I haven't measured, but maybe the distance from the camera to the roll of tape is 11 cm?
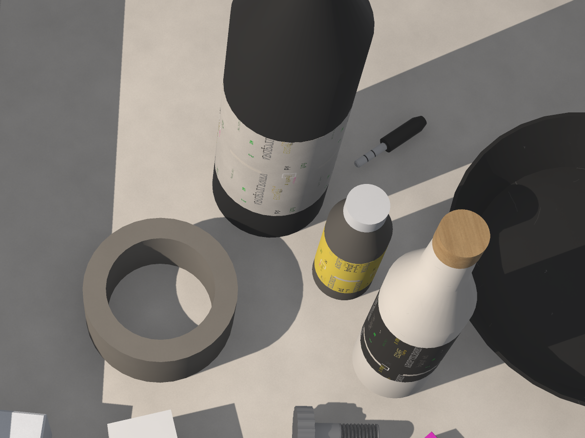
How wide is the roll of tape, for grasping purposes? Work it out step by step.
Depth ≈ 87.1 cm
Endpoints: (83, 300), (237, 300)
Size in the image = 237 − 83 = 154 px
Focal length ≈ 1250 px
Real size = depth × size in the image ÷ focal length = 87.1 × 154 ÷ 1250 = 10.7 cm
